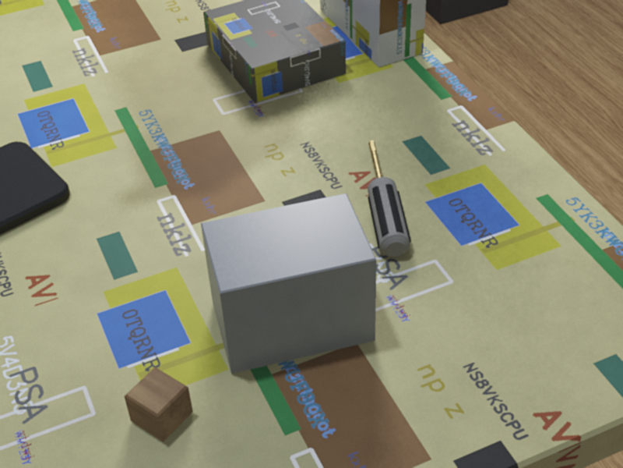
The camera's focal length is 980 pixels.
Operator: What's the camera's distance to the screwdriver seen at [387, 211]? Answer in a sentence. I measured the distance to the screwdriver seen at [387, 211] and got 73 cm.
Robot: The range from the camera to the screwdriver seen at [387, 211] is 73 cm.
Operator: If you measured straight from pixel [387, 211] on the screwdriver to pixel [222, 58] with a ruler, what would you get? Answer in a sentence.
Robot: Pixel [387, 211] on the screwdriver and pixel [222, 58] are 28 cm apart.
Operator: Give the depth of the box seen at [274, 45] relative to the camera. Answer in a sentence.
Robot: The camera sees the box seen at [274, 45] at a depth of 88 cm.
